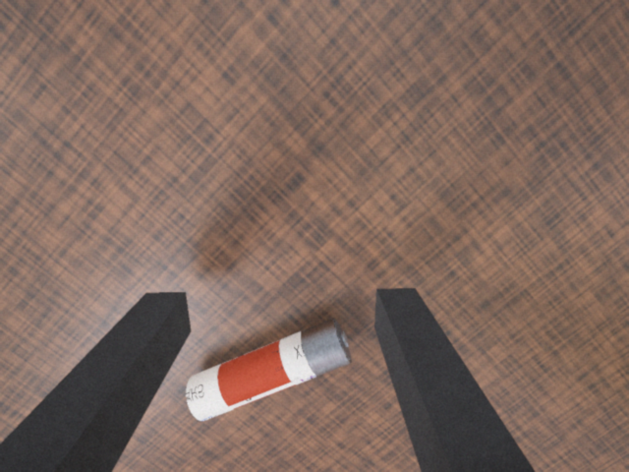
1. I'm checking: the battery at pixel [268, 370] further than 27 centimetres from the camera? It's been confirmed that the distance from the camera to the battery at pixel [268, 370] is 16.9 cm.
No.
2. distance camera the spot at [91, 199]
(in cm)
About 16.7 centimetres.
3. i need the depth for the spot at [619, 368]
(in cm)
About 19.9 centimetres.
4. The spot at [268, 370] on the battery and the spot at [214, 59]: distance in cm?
About 14.7 centimetres.
